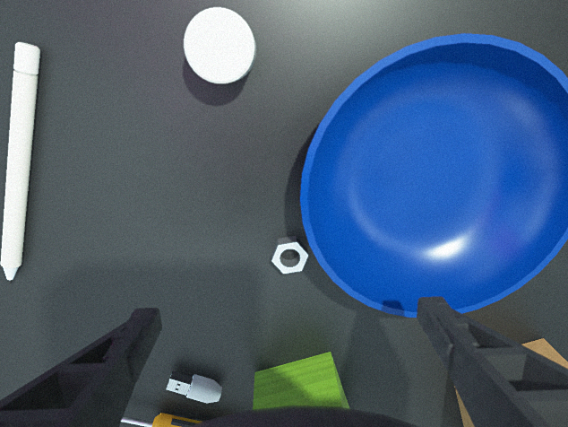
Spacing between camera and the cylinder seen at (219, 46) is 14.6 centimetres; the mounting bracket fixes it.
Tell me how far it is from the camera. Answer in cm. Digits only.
14.6
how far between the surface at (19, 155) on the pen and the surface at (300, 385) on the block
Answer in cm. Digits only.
17.4
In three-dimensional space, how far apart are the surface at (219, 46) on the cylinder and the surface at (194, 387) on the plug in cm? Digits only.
17.3
